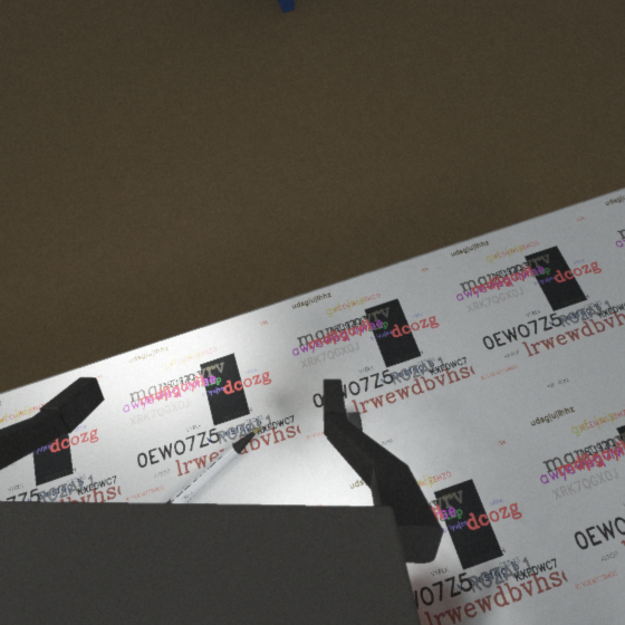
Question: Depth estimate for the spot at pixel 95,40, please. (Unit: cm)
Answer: around 154.9 cm

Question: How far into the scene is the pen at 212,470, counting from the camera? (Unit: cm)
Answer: around 21.1 cm

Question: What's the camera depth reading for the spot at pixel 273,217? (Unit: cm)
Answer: around 127.2 cm

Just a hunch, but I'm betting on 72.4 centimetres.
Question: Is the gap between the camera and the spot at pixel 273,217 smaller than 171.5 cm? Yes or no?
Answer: yes

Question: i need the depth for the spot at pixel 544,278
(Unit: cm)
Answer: around 24.2 cm

